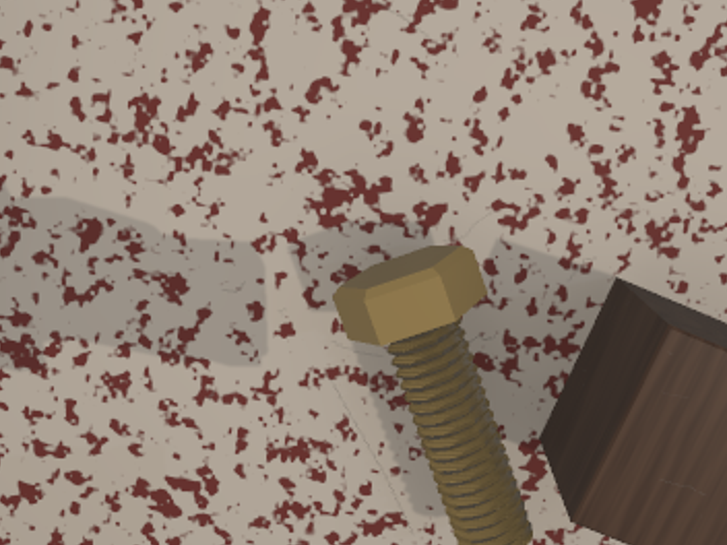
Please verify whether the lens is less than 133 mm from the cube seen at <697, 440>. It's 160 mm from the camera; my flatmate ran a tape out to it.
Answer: no
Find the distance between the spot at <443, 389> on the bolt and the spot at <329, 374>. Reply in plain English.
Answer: A straight line from the spot at <443, 389> on the bolt to the spot at <329, 374> would be 33 mm long.
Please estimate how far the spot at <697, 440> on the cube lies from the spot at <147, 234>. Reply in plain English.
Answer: Going straight from the spot at <697, 440> on the cube to the spot at <147, 234> covers 122 mm.
